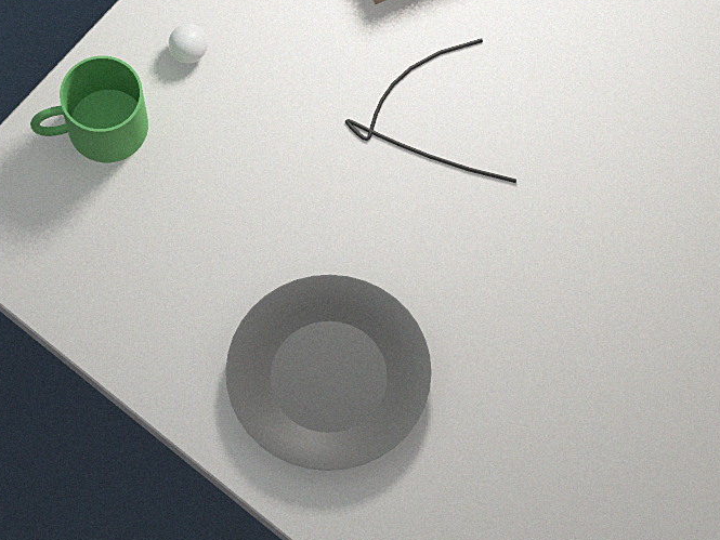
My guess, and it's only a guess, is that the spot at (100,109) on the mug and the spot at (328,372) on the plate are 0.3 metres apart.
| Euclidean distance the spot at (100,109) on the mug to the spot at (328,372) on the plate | 0.4 metres. |
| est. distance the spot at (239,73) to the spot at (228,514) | 0.8 metres. |
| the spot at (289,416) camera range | 2.8 metres. |
